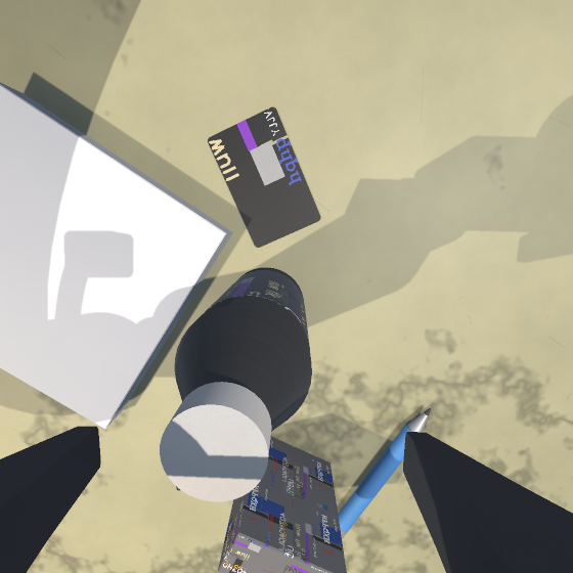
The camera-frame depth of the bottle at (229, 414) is 0.09 meters.
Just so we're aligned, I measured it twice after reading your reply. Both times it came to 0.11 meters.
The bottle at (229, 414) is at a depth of 0.11 meters.
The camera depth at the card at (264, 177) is 0.3 meters.
